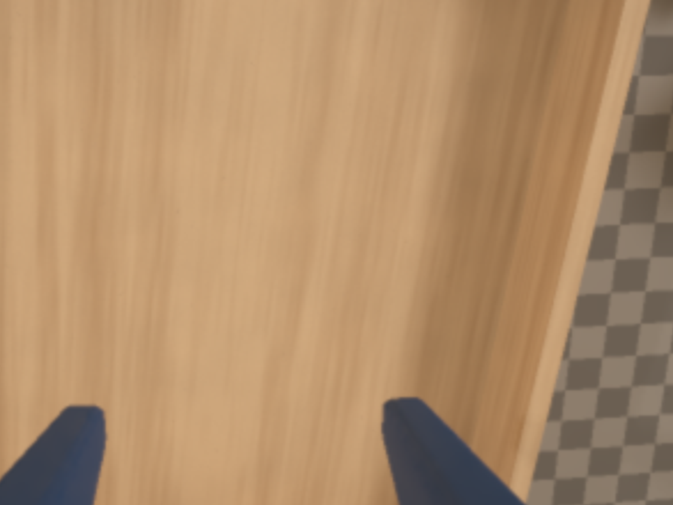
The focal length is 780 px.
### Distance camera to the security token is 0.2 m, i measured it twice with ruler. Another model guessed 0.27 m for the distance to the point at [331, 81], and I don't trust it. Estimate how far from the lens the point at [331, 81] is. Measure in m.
The camera sees the point at [331, 81] at a depth of 0.223 m.

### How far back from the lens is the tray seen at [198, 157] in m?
Along the camera's viewing axis, the tray seen at [198, 157] is 0.223 m out.

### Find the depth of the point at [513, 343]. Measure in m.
The depth of the point at [513, 343] is 0.25 m.

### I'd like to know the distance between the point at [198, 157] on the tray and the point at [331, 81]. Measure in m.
The direct distance between the point at [198, 157] on the tray and the point at [331, 81] works out to 0.044 m.

